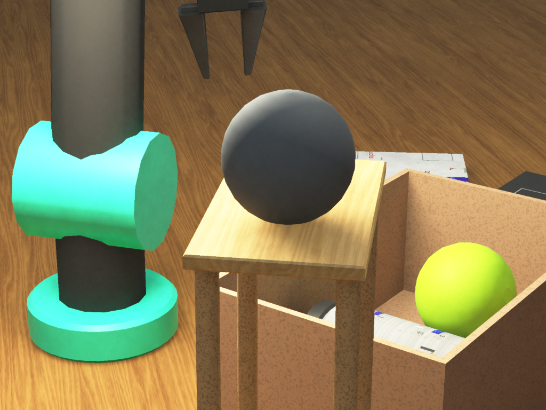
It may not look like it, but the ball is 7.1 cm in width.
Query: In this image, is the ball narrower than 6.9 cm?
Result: Nope.
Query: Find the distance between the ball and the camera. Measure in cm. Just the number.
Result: 65.3
